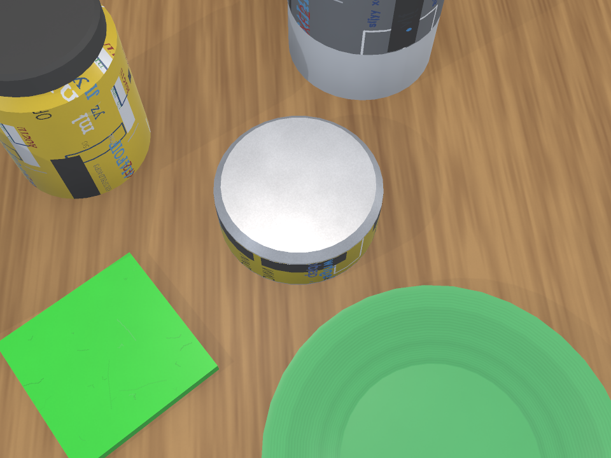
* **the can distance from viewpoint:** 33.6 centimeters
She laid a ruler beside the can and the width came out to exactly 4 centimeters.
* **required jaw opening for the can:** 4 centimeters
